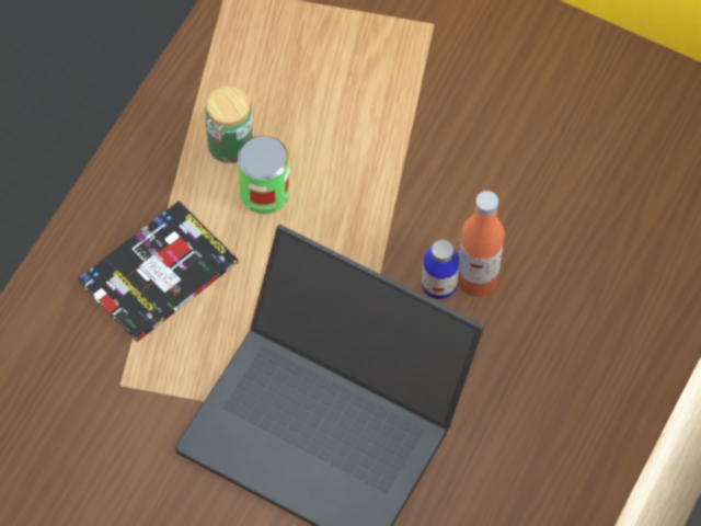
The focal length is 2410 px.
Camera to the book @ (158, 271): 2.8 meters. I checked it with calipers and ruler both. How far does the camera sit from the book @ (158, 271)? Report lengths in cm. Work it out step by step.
Distance from the camera = 280.0 cm (given)
Answer: 280.0 cm
